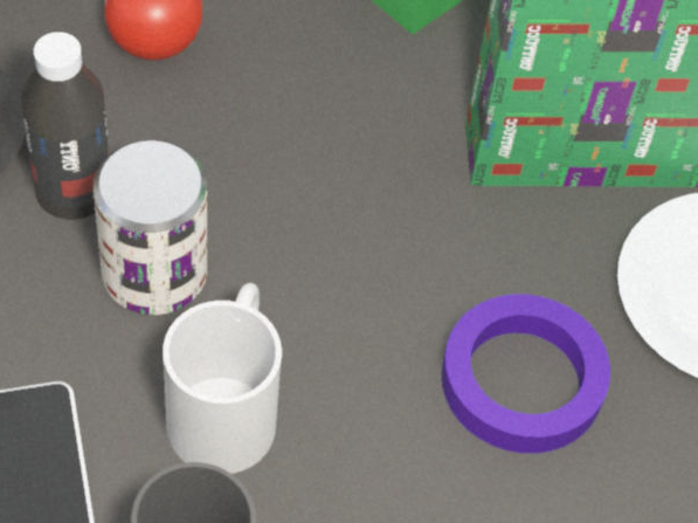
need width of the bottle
Approximately 5.4 cm
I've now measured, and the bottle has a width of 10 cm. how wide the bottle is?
10 cm
